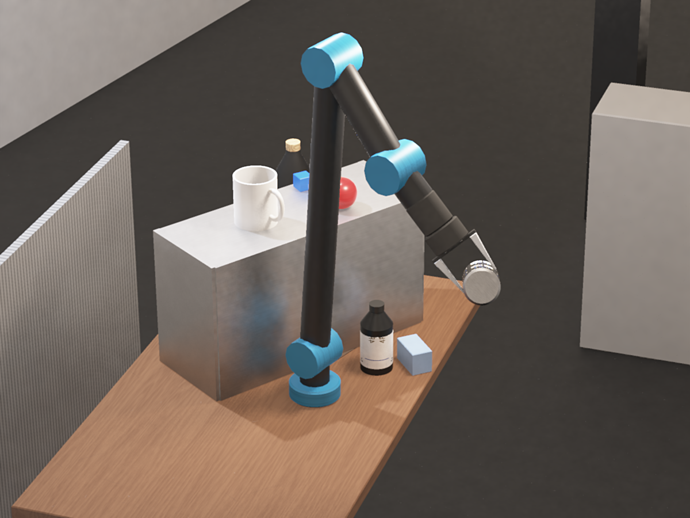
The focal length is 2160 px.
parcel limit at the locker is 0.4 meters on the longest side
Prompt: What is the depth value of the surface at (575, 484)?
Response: 5.6 meters

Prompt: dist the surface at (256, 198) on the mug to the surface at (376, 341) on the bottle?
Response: 0.4 meters

